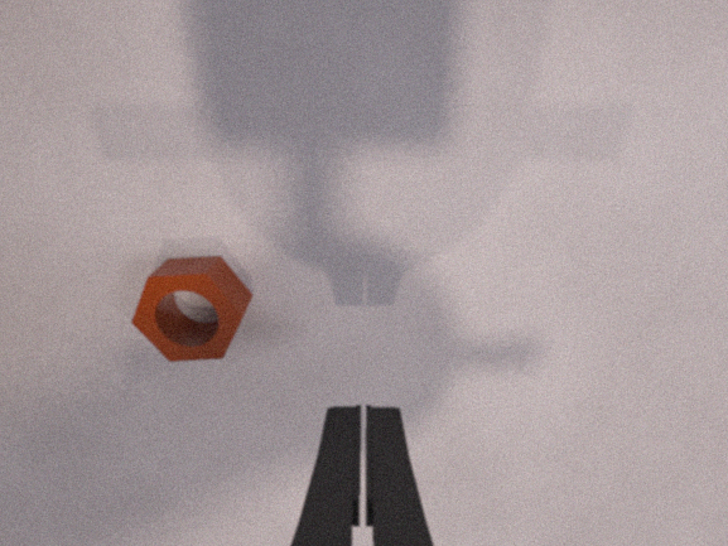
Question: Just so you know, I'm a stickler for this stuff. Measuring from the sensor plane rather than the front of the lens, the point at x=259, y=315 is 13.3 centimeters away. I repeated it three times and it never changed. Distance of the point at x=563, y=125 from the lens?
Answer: 11.4 centimeters.

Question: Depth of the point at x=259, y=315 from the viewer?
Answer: 13.3 centimeters.

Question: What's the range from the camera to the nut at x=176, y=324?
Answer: 12.6 centimeters.

